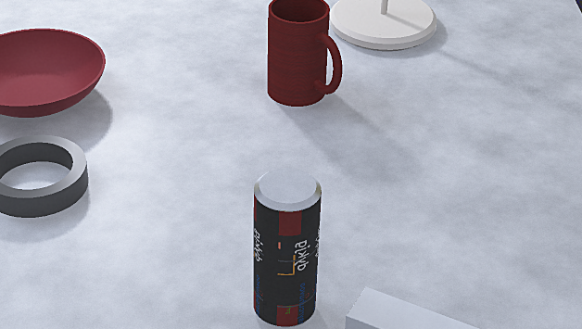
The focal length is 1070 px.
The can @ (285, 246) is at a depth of 84cm.
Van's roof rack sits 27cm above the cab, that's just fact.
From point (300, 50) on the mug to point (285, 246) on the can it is 34cm.
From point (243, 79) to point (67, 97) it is 21cm.
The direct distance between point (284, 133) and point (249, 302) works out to 25cm.
